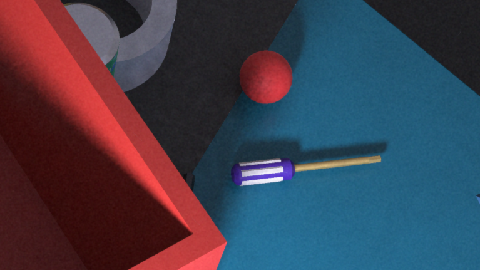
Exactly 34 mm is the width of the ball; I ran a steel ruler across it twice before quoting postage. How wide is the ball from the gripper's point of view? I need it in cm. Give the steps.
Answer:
True size ≈ 3.4 cm (from the question)
There's nothing to calculate: the width is 3.4 cm.
